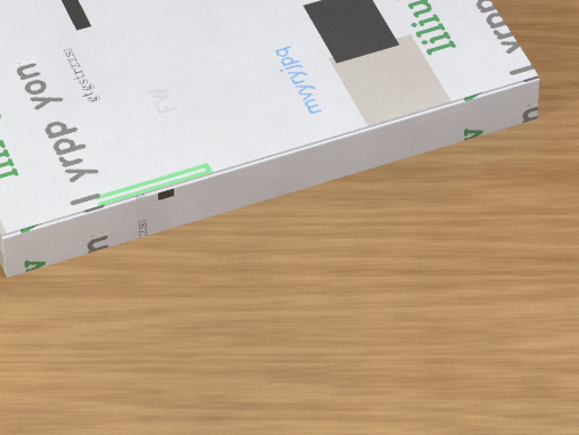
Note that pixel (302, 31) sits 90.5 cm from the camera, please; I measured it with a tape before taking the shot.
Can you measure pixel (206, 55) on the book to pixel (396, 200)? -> Approximately 6.6 cm.
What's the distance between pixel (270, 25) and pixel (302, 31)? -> Approximately 0.9 cm.
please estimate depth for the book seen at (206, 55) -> Approximately 89.9 cm.
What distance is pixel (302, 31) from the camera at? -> 90.5 cm.
